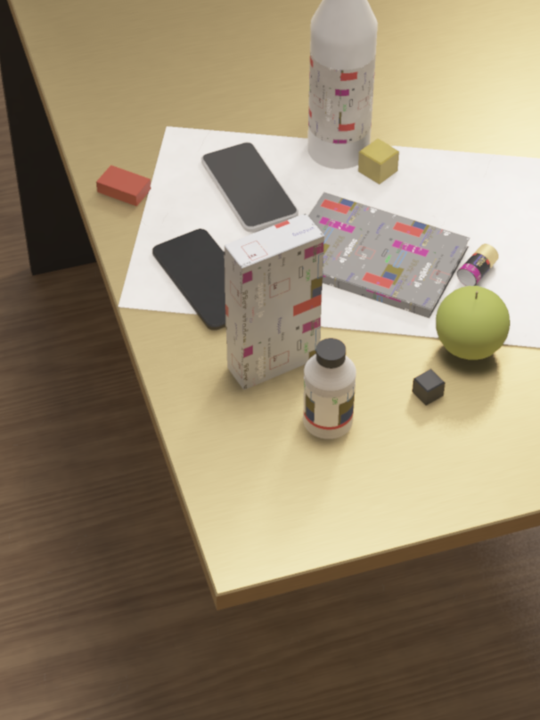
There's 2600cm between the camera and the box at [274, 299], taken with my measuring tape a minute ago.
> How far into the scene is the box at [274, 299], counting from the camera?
That 2600cm doesn't fit this picture. I'd estimate 165cm.
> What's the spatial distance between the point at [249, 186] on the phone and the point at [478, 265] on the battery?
30cm.
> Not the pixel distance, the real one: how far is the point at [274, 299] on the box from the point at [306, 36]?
61cm.
